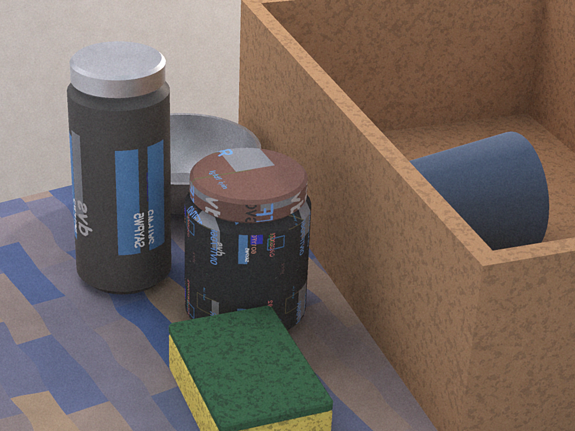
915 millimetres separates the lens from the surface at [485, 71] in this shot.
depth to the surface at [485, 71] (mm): 915
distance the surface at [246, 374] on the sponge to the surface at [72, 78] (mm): 185
